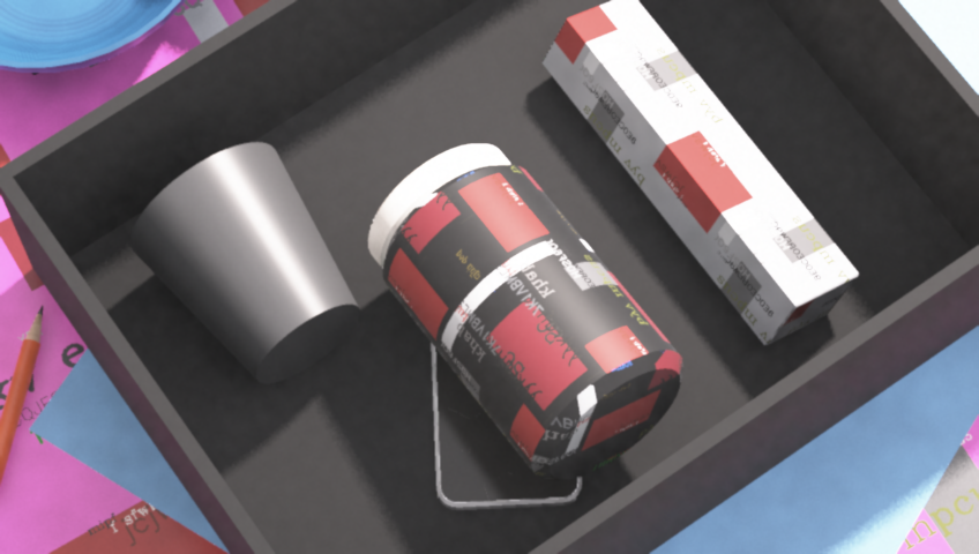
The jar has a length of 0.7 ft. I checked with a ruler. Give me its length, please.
0.7 ft
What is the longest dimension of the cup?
roughly 0.5 ft
